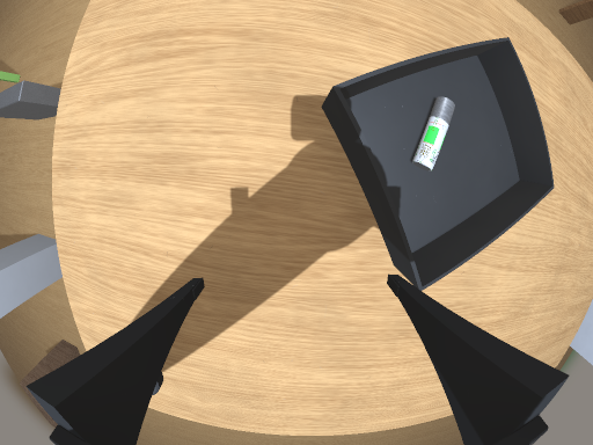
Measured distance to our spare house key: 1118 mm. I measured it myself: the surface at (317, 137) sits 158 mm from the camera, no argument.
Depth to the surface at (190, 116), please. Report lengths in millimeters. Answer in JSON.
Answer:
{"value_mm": 151}
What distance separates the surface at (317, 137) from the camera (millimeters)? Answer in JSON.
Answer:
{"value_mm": 158}
